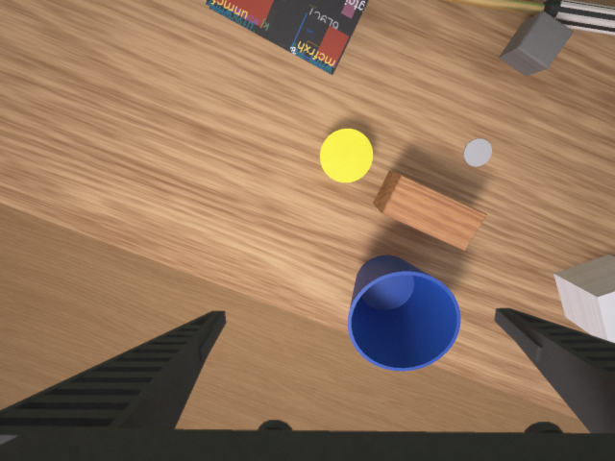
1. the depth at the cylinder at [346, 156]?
Around 28.5 cm.
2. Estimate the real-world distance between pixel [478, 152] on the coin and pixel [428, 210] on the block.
Around 9.1 cm.
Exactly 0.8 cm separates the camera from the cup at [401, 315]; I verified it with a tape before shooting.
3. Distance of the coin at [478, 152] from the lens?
Around 29.5 cm.
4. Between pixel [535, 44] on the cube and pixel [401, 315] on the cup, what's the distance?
Around 26 cm.
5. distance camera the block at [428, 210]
Around 25.9 cm.
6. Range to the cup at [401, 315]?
0.8 cm can't be right. It looks like about 32.5 cm.
